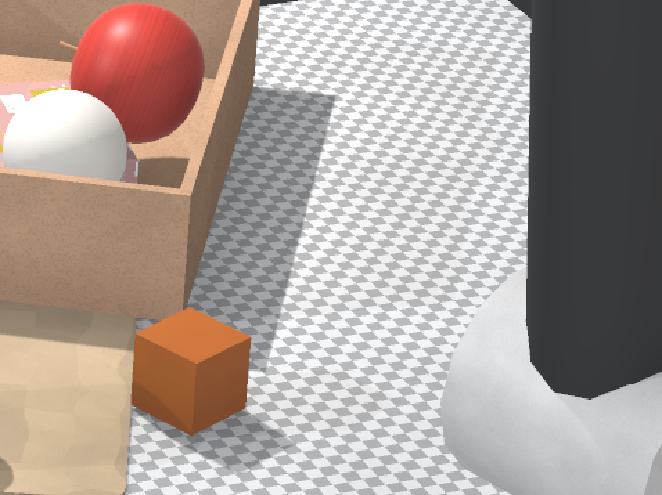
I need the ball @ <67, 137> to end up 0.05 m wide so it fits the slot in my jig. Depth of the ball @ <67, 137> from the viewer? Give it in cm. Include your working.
Physical size ≈ 6.3 cm
Edge pixels: (8, 125), (125, 139)
Size in pixels = sqrt((125 - 8)^2 + (139 - 125)^2) = 118 px
Focal length ≈ 3980 px
Distance = focal length * physical size / size in pixels = 3980 * 6.3 / 118 = 212.5 cm
